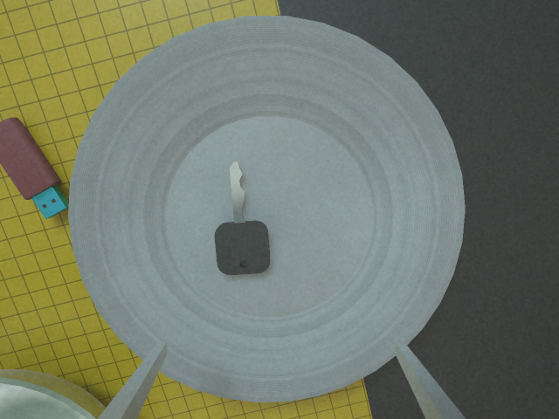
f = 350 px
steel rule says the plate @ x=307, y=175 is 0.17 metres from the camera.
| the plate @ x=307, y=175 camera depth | 0.17 metres |
